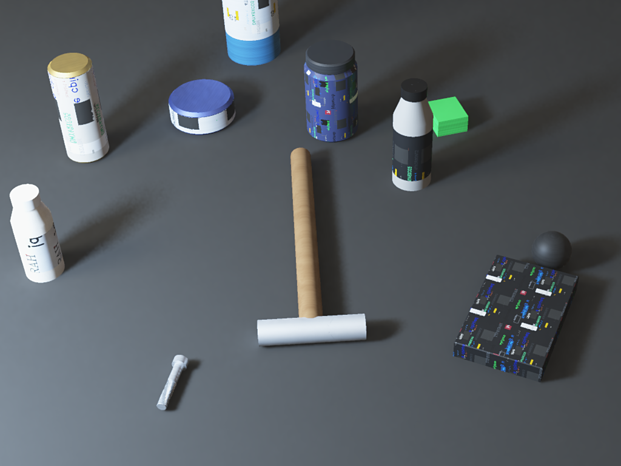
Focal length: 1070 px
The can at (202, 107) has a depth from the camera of 54.1 inches.
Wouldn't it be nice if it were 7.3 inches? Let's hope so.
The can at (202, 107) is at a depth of 54.1 inches.
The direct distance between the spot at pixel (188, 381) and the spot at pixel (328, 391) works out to 5.6 inches.
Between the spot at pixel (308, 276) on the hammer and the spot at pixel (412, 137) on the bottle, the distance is 8.5 inches.
